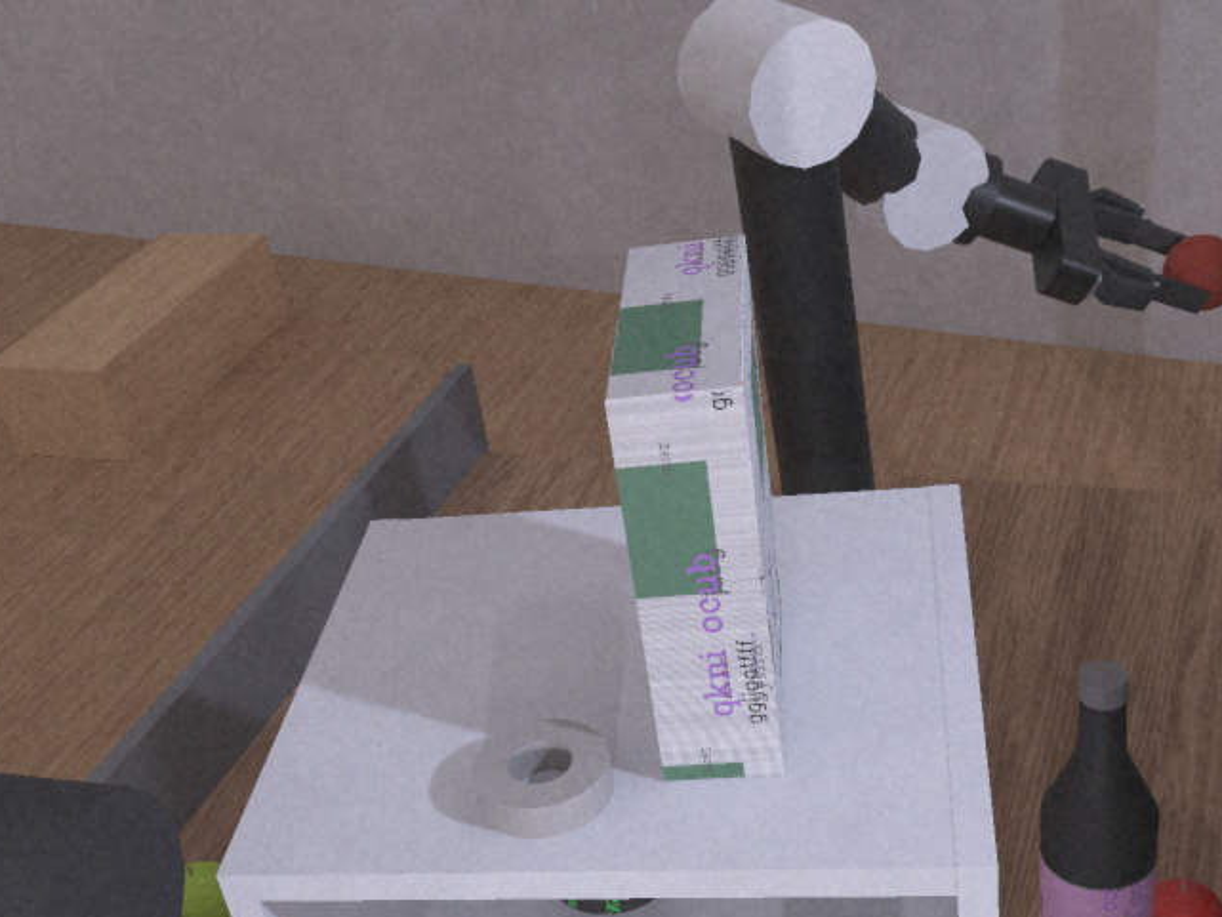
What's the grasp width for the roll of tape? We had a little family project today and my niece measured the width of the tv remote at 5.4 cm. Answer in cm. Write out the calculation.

Depth ≈ 78.1 cm
Edge pixels: (476, 795), (608, 762)
Span in pixels = √((608 − 476)² + (795 − 762)²) = 136 px
Focal length ≈ 1660 px
Real span = depth × span in pixels ÷ focal length = 78.1 × 136 ÷ 1660 = 6.4 cm
